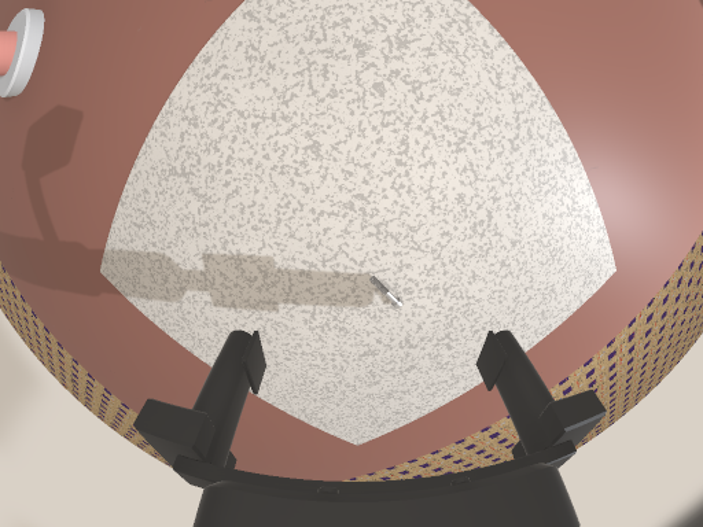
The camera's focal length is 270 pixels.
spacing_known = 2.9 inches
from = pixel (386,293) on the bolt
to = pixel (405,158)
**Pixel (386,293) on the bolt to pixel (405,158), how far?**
2.9 inches.

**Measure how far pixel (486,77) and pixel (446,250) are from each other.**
Approx. 3.8 inches.

